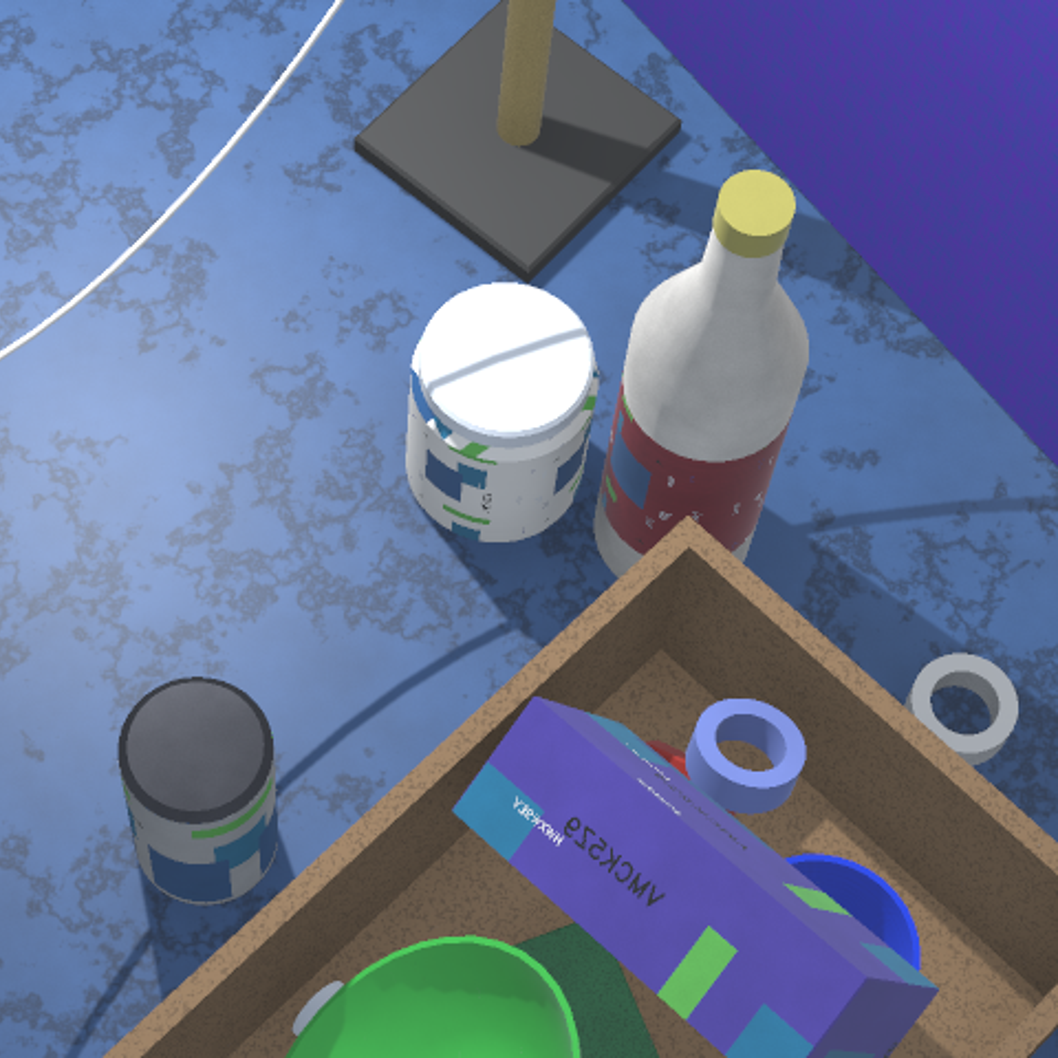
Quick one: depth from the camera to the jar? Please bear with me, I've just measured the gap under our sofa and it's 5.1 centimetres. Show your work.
True span ~ 8.2 cm
Opposite edges: (410, 397), (589, 427)
Span in pixels = sqrt((589 - 410)**2 + (427 - 397)**2) = 181 px
Focal length ~ 2860 px
Distance from the camera = focal length * true span / span in pixels = 2860 * 8.2 / 181 = 129.6 cm
